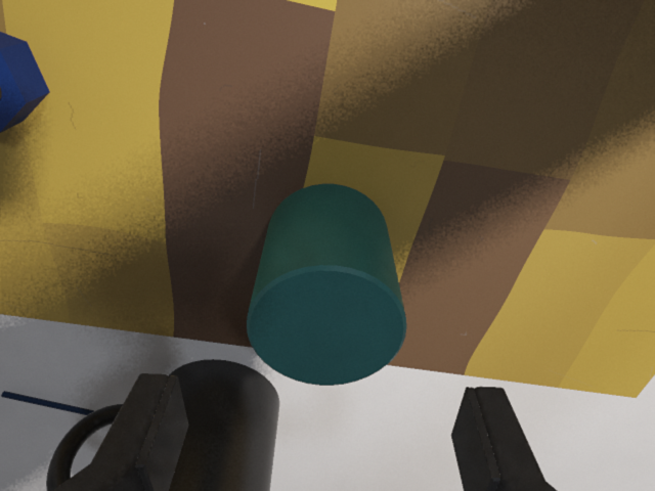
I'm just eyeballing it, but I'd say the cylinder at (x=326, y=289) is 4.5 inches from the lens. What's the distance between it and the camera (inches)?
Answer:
5.8
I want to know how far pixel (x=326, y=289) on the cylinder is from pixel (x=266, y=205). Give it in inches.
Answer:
2.8
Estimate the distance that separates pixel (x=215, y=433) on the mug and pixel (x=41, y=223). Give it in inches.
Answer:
5.1
